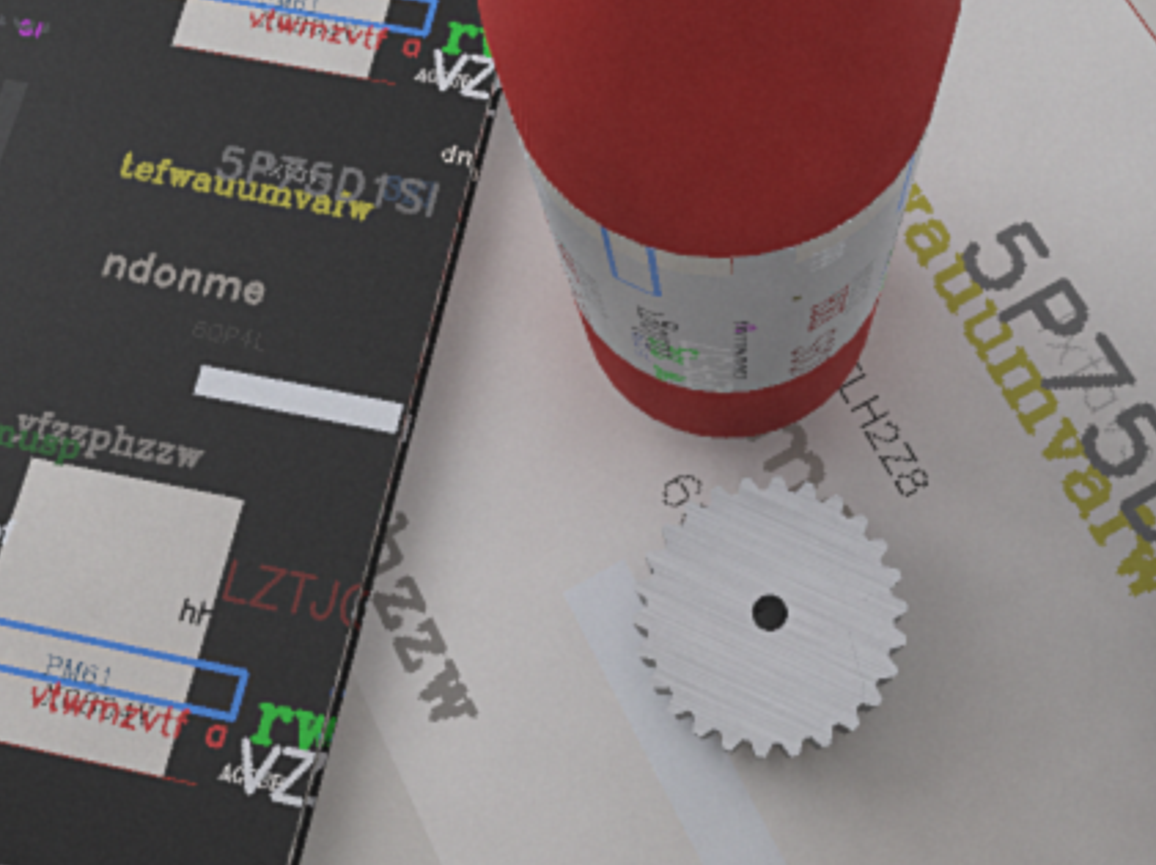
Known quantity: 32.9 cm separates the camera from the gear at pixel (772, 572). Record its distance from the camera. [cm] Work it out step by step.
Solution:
Distance = 32.9 cm (as stated)
There's nothing to calculate: the depth is 32.9 cm.
